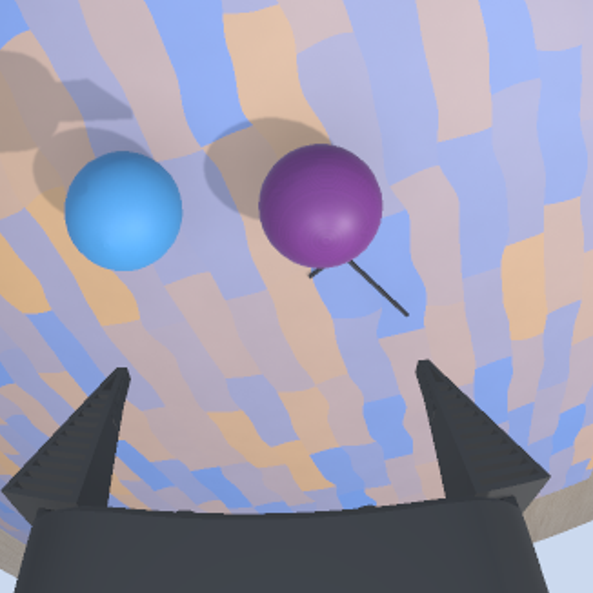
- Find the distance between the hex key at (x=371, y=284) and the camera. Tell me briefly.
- 332 mm or so.
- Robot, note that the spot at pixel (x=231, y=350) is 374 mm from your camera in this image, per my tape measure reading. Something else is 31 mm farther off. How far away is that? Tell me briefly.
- That comes to 405 mm.
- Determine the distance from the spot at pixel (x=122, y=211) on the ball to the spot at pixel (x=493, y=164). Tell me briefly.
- Straight line: 221 mm.
